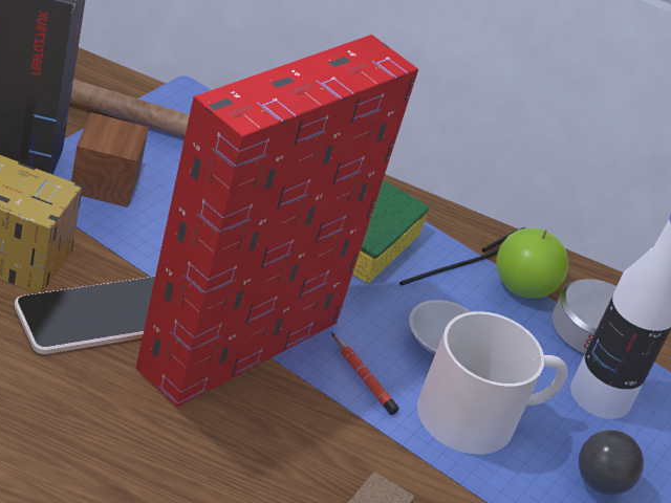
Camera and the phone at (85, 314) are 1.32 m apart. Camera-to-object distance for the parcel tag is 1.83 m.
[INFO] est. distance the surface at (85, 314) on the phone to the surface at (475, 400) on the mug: 0.35 m
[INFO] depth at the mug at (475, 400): 1.27 m
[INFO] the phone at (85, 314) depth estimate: 1.32 m
